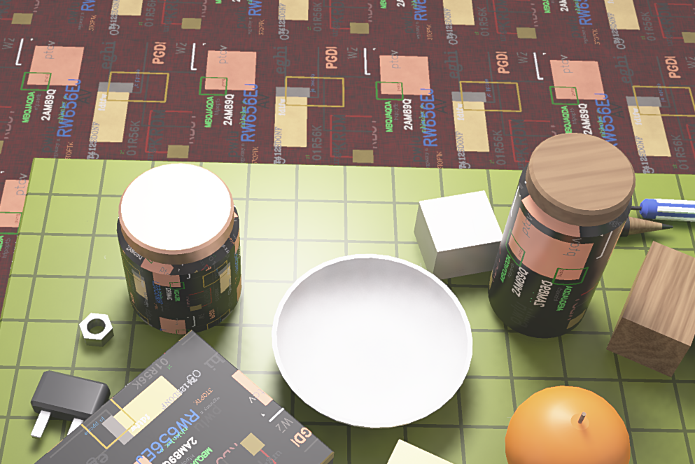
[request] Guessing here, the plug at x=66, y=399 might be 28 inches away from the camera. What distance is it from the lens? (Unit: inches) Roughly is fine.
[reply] 27
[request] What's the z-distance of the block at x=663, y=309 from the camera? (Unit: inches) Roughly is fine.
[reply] 28
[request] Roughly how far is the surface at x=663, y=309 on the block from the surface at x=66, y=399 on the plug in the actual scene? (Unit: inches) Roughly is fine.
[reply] 15
